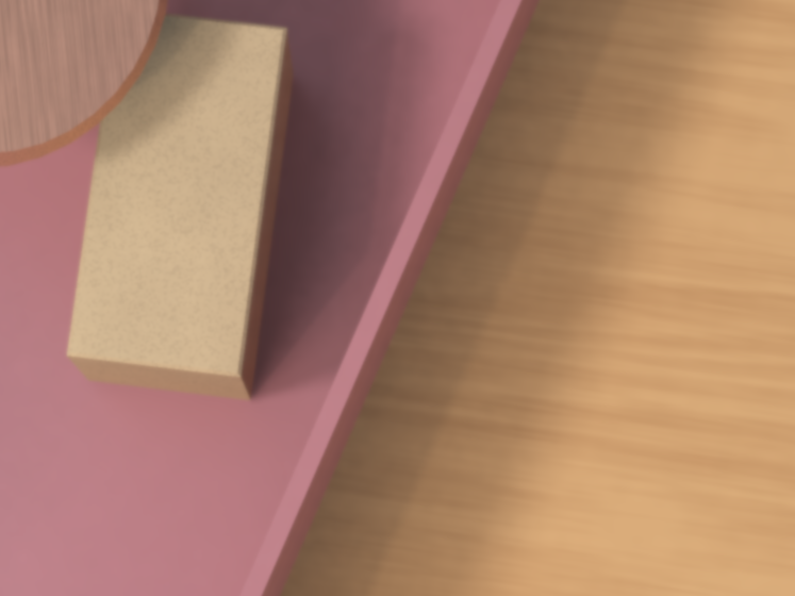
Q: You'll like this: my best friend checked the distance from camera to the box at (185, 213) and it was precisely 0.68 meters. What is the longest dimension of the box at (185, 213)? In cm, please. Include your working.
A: Depth ~ 68.0 cm (from the question)
Edges: (157, 388), (205, 19)
Size in the image = sqrt((205 - 157)**2 + (388 - 19)**2) = 372 px
Focal length ~ 2940 px
True size = depth * size in the image / focal length = 68.0 * 372 / 2940 = 8.6 cm
